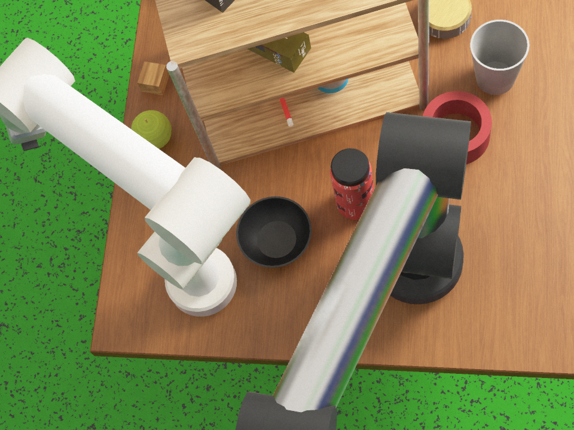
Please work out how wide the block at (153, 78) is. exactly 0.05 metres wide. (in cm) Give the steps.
Physical size ≈ 5.0 cm (from the question)
No estimate is needed, so the answer is 5.0 cm.
